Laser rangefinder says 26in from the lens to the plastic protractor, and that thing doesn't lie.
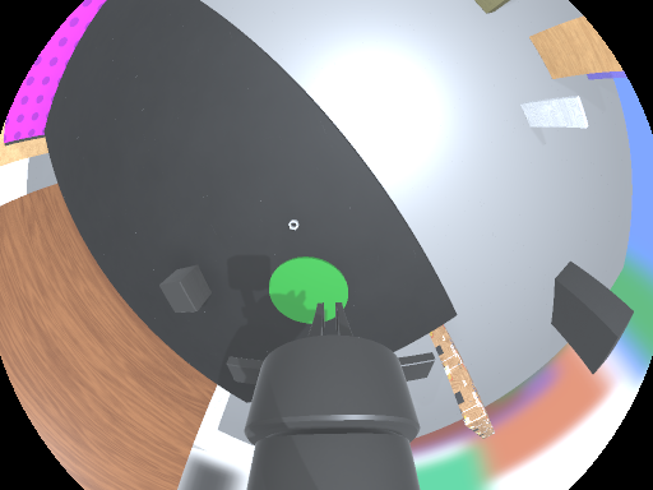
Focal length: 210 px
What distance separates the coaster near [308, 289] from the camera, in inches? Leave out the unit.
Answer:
10.1
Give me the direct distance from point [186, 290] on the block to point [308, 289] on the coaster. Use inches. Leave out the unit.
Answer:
6.1
